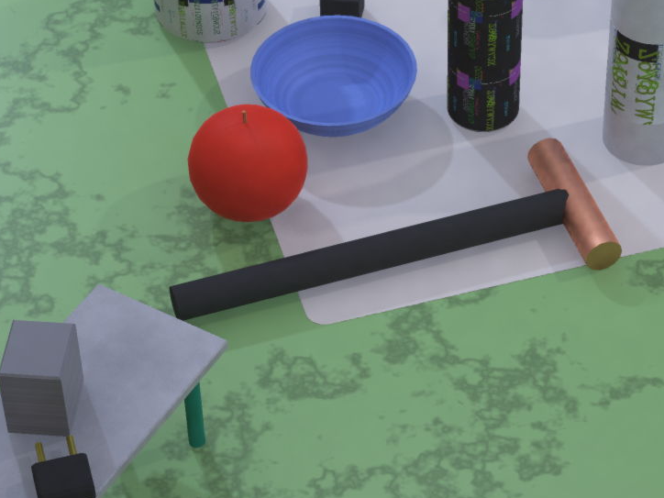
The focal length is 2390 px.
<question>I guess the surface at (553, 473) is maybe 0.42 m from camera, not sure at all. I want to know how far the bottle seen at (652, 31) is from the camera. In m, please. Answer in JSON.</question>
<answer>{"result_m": 1.62}</answer>
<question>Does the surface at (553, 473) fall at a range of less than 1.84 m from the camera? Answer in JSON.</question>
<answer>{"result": true}</answer>
